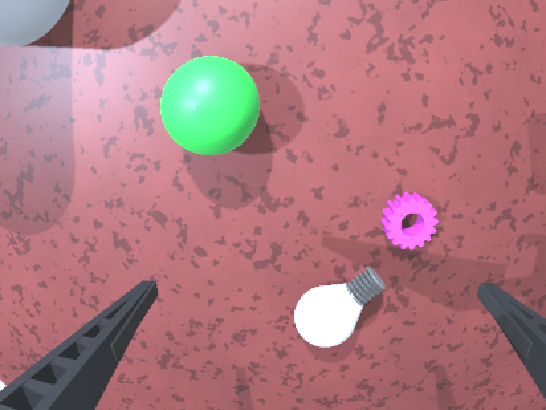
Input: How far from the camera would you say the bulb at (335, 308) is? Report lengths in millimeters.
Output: 170 mm
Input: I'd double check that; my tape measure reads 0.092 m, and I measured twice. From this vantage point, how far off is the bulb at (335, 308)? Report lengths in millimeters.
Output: 92 mm
